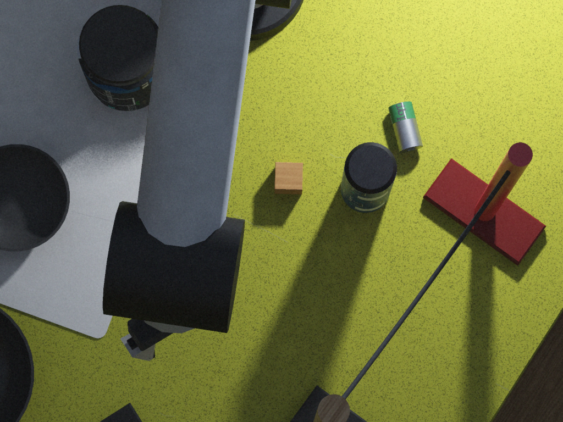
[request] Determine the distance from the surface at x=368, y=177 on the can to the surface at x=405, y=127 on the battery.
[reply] About 0.14m
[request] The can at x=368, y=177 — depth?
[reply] About 2.2m
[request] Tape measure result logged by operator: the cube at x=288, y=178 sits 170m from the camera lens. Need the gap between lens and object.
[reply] About 2.3m, going by the photo. Is 170m a typo?
